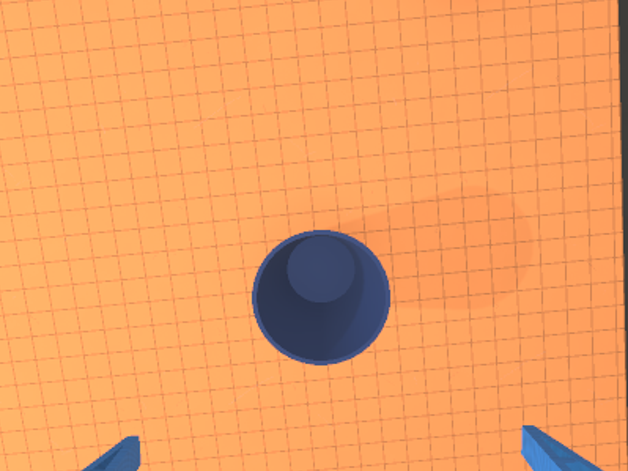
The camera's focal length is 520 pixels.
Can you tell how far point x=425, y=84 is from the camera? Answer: Approximately 401 mm
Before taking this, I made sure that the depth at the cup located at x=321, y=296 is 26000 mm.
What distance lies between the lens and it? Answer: It looks closer to 419 mm, so I'd double-check that 26000 mm.
